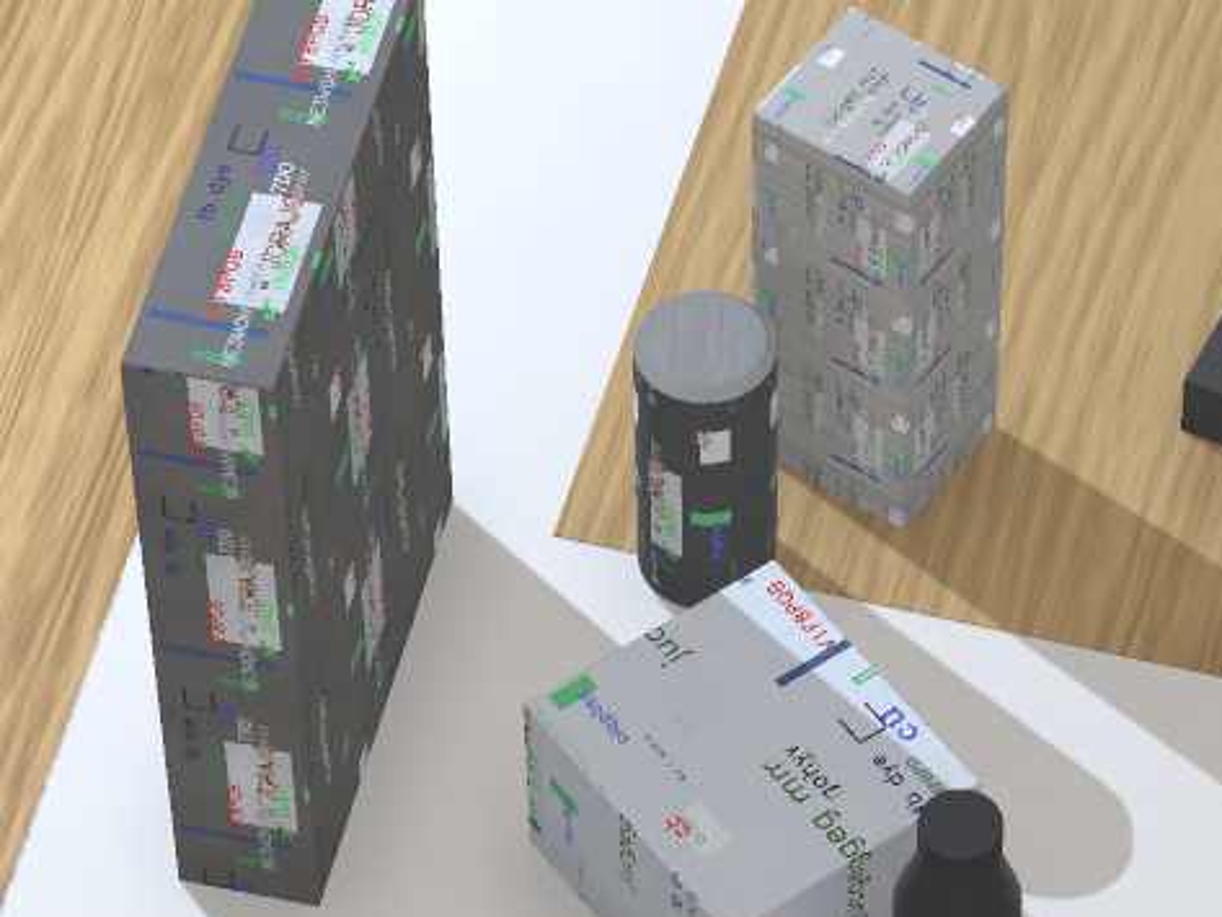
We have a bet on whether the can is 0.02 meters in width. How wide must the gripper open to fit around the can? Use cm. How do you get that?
Distance from the camera ≈ 263.2 cm
Edges: (636, 449), (776, 449)
Span in pixels = 776 − 636 = 140 px
Focal length ≈ 7100 px
Physical span = distance from the camera × span in pixels ÷ focal length = 263.2 × 140 ÷ 7100 = 5.2 cm
